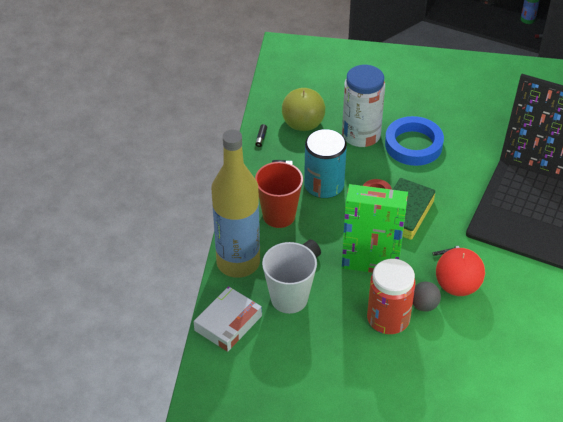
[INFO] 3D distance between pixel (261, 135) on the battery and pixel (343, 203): 0.22 meters
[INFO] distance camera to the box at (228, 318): 1.78 meters
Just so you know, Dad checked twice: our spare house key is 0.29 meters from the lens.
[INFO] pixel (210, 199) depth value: 3.01 meters
